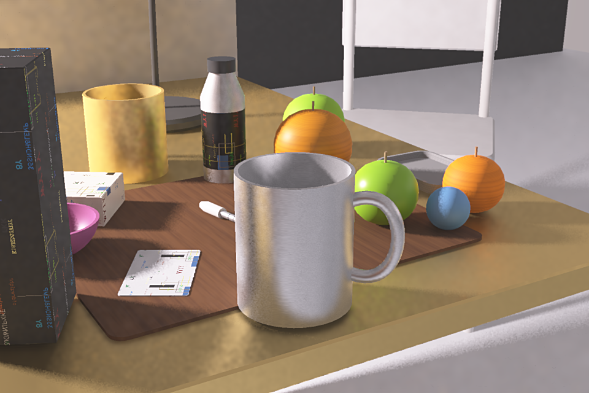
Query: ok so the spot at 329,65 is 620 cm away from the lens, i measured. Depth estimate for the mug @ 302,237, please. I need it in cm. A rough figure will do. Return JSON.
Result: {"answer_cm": 68}
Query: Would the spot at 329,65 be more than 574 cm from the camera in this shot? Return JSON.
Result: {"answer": true}
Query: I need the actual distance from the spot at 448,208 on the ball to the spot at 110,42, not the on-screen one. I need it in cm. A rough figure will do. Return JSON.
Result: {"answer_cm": 101}
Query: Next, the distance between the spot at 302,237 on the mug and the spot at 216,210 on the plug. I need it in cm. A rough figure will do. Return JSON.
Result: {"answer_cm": 30}
